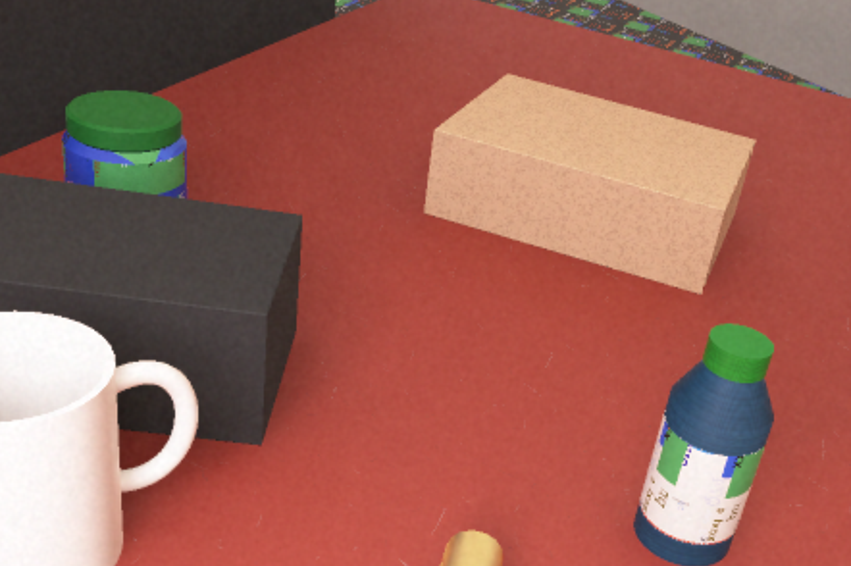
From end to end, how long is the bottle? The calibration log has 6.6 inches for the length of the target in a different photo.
4.8 inches
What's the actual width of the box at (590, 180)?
8.8 inches
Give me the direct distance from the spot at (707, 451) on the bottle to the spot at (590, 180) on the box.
12.7 inches
